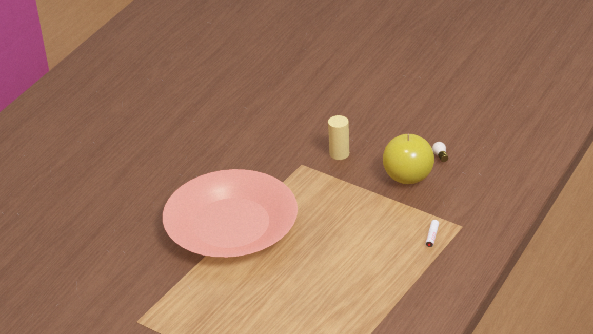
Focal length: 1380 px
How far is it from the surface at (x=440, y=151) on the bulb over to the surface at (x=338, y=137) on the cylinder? ~14 cm
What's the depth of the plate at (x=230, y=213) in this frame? ~187 cm
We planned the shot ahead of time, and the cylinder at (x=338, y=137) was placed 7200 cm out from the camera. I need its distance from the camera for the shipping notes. Roughly 193 cm. The 7200 cm figure must have the wrong number or unit.
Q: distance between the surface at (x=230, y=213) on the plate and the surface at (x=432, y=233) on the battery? ~28 cm
